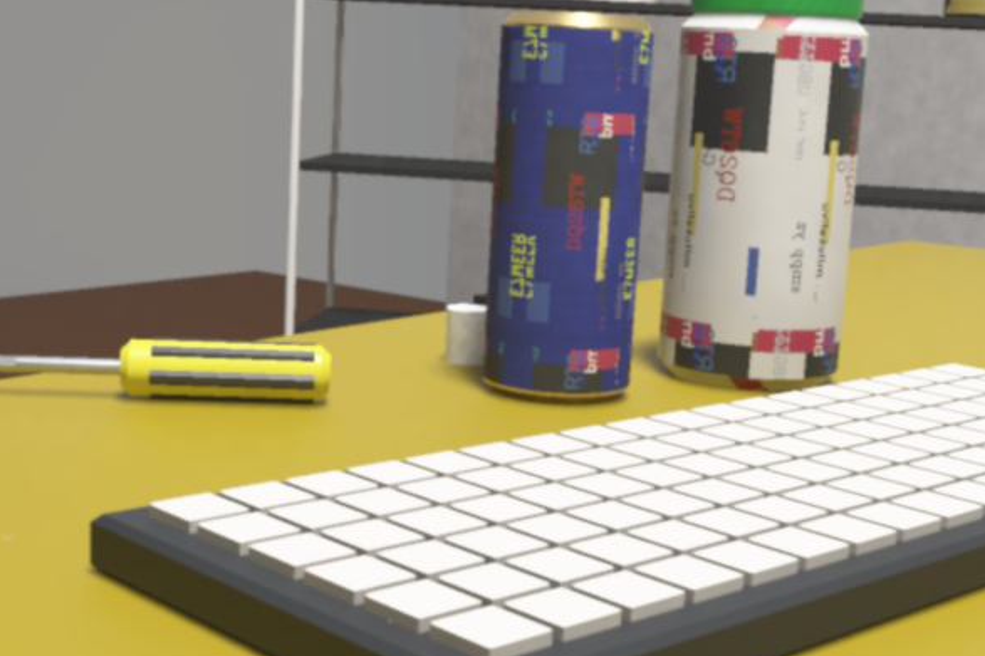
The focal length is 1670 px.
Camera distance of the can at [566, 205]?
56.7 centimeters.
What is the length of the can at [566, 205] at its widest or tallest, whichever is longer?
13.2 centimeters.
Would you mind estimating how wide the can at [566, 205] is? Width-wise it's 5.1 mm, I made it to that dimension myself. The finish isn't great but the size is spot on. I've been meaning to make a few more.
About 5.1 centimeters, going by the photo. Is 5.1 mm a typo?
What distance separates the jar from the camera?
60.6 centimeters.
